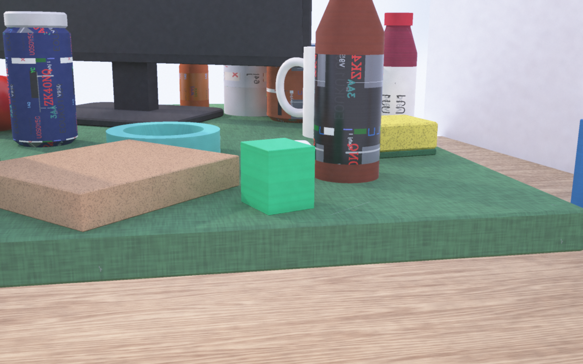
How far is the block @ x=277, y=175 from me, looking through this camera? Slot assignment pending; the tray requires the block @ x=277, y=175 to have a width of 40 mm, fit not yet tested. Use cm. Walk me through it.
True size ~ 5.1 cm
Opposite edges: (241, 177), (314, 176)
Size in the image = sqrt((314 - 241)**2 + (177 - 176)**2) = 73 px
Focal length ~ 630 px
Depth = focal length * true size / size in the image = 630 * 5.1 / 73 = 44.0 cm
